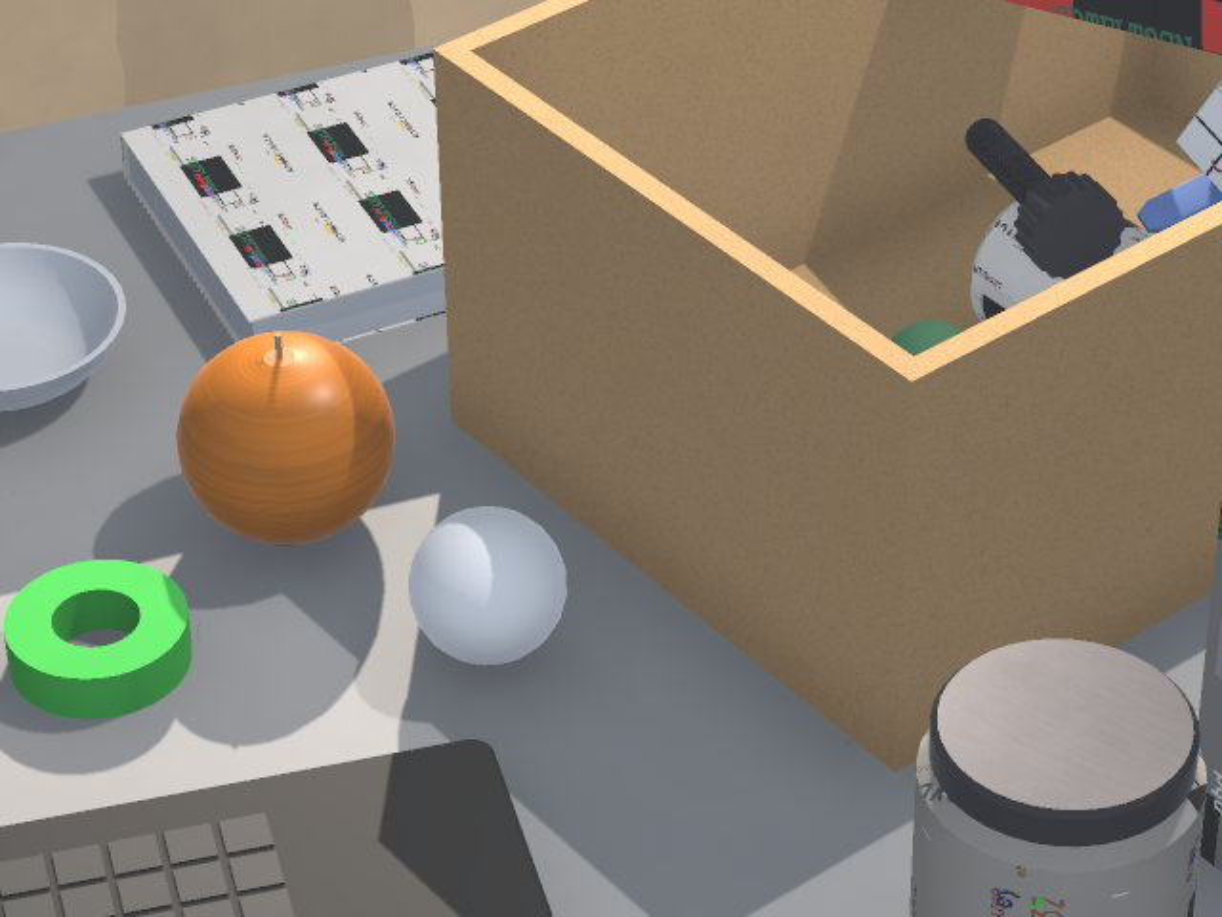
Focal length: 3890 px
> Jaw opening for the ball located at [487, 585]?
My estimate is 5.5 cm.
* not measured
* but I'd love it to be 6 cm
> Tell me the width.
Just about 5.5 cm.
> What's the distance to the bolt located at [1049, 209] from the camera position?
The depth is 145.3 cm.
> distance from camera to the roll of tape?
That's 137.4 cm.
